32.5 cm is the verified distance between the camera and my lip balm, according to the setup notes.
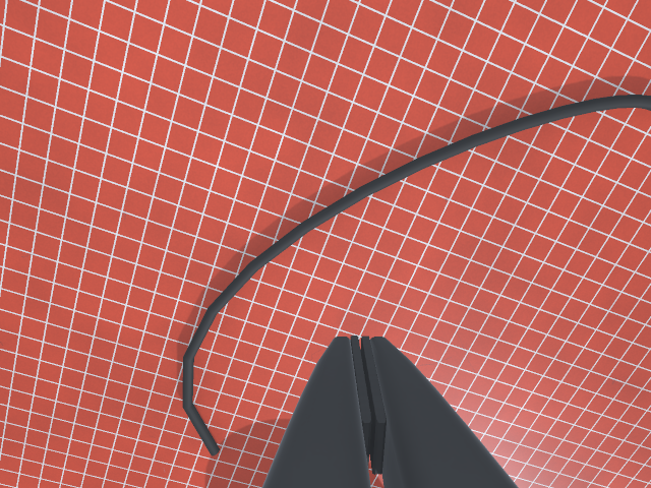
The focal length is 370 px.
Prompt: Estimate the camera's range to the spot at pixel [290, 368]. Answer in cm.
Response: about 17.1 centimetres

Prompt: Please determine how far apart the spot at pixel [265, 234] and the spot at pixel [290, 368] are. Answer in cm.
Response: about 6.4 centimetres

